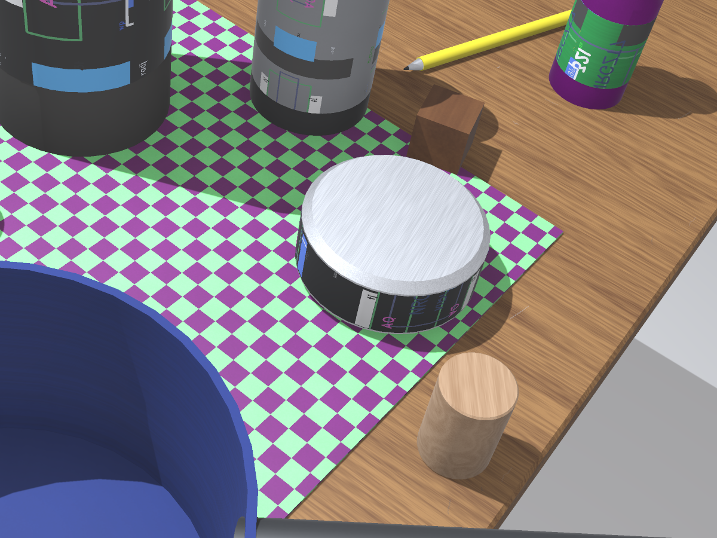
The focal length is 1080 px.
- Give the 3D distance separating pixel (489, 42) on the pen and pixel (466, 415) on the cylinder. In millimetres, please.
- 291 mm
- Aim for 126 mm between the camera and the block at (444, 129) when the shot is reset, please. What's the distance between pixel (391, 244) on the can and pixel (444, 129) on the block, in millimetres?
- 96 mm
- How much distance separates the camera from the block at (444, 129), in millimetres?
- 532 mm
